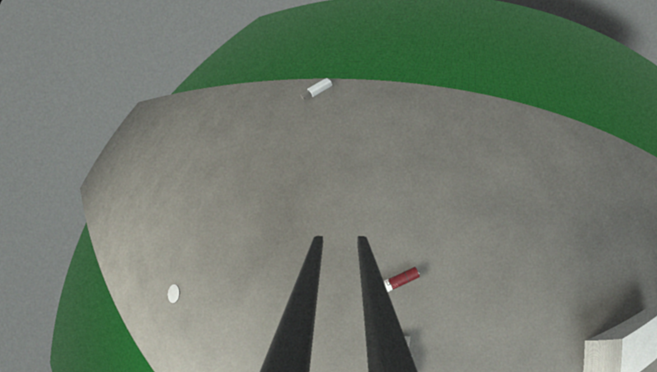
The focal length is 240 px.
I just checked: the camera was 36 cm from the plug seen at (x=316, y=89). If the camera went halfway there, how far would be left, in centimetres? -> That would be 18 cm.
